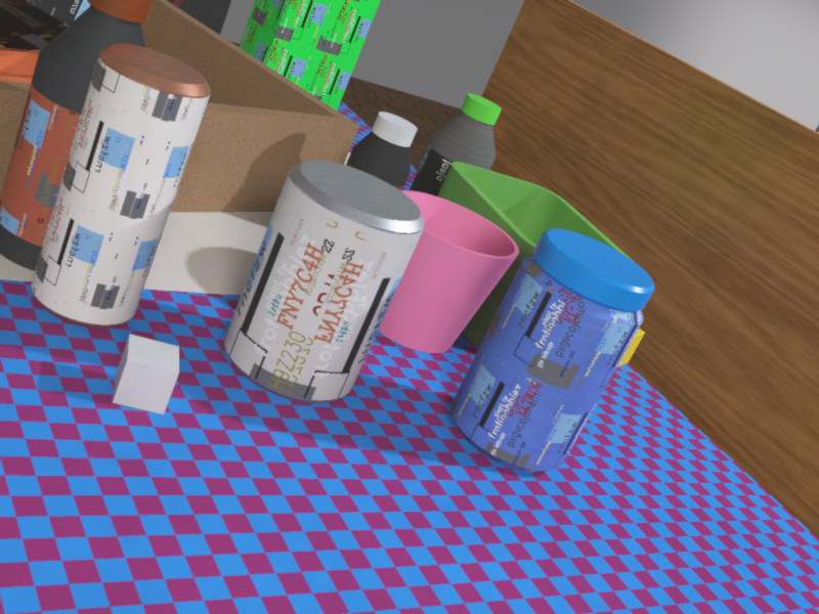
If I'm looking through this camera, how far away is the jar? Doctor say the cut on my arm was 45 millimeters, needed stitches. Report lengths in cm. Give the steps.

Actual size ≈ 13.3 cm
Endpoints: (497, 462), (605, 245)
Size in pixels = √((605 − 497)² + (462 − 245)²) = 242 px
Focal length ≈ 1010 px
Distance from the camera = focal length × actual size ÷ size in pixels = 1010 × 13.3 ÷ 242 = 55.5 cm
